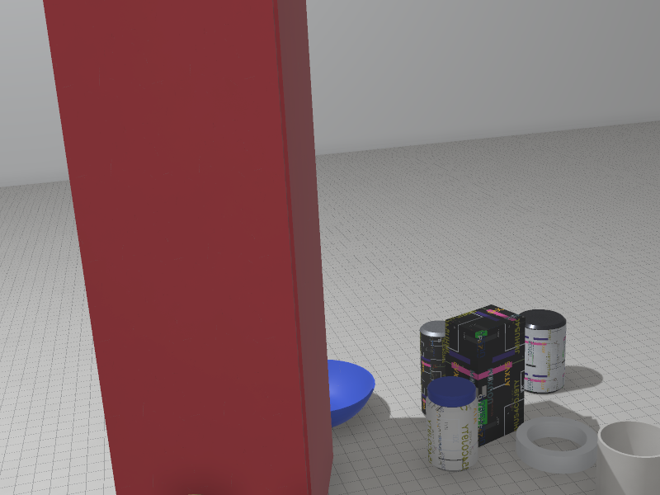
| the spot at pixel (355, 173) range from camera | 281.6 centimetres. |
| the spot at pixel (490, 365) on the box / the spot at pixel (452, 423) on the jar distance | 10.3 centimetres. |
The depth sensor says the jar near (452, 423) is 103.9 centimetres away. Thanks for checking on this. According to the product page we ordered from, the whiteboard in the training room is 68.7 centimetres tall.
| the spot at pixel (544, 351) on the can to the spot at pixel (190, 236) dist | 64.3 centimetres. |
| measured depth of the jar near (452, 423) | 103.9 centimetres. |
